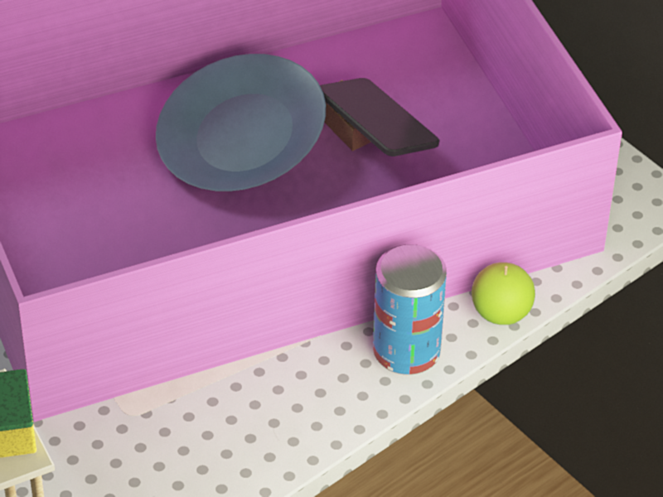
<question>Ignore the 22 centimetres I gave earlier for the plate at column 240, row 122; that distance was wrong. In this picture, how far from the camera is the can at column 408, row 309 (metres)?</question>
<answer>Estimated at 2.18 metres.</answer>
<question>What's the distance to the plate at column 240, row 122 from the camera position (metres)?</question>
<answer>About 2.46 metres.</answer>
